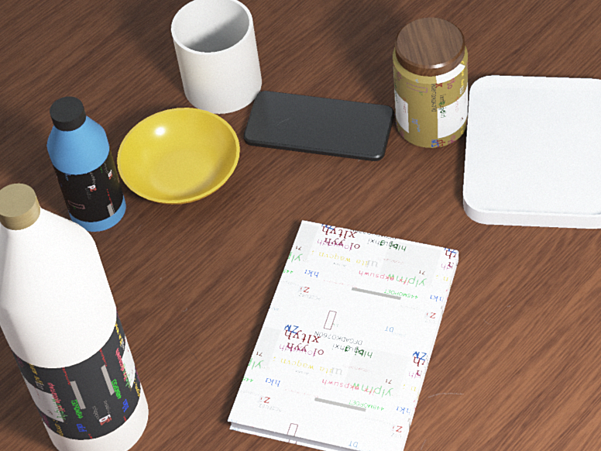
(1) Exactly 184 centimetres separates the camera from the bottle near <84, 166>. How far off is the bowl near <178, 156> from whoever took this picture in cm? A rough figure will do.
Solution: 200
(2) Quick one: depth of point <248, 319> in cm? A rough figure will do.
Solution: 184
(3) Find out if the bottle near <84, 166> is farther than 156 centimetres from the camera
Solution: yes
